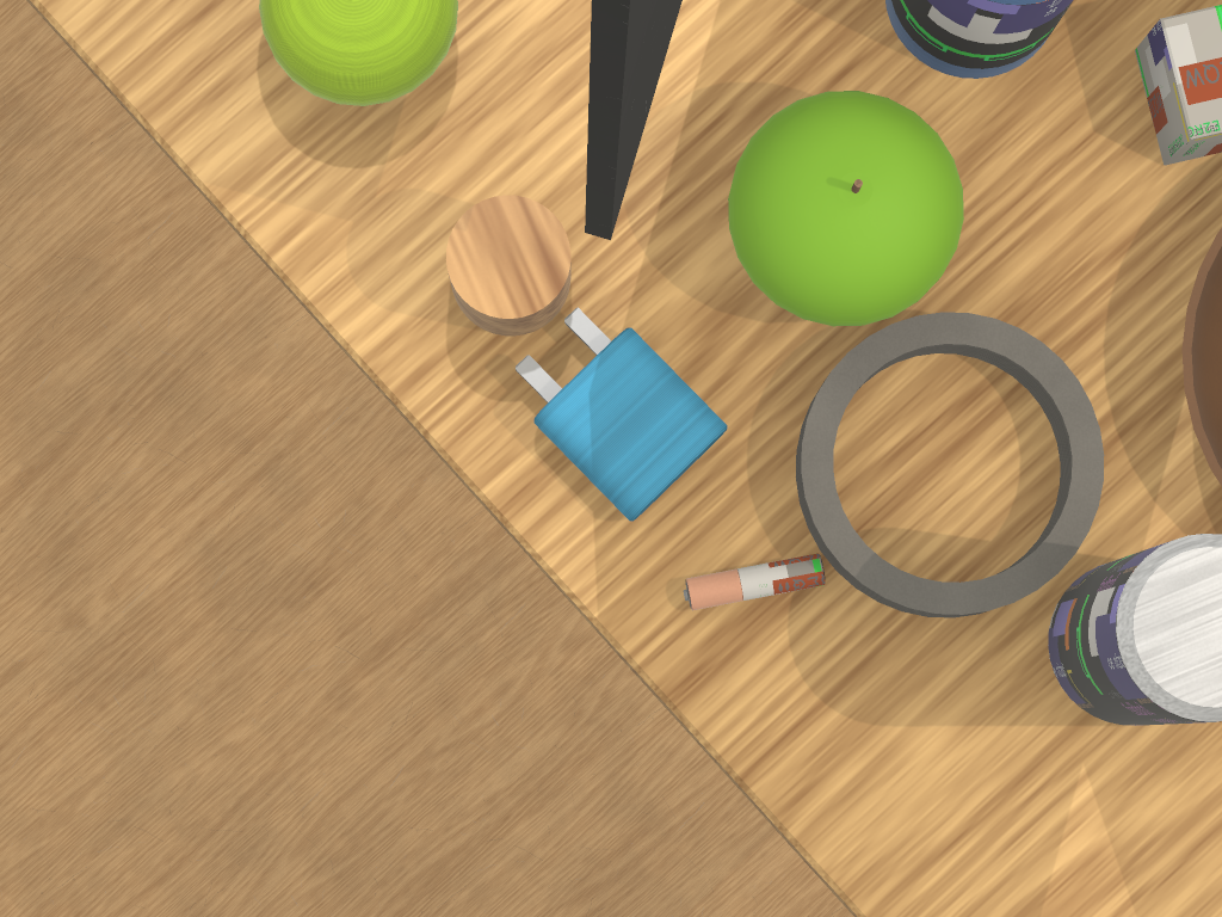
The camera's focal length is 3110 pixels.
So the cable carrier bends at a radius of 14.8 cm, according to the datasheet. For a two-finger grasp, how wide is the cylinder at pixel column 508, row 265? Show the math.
Distance: about 97.4 cm
Edge pixels: (446, 265), (569, 265)
Size in pixels = 569 - 446 = 123 px
Physical size = distance * size in pixels / focal length = 97.4 * 123 / 3110 = 3.9 cm
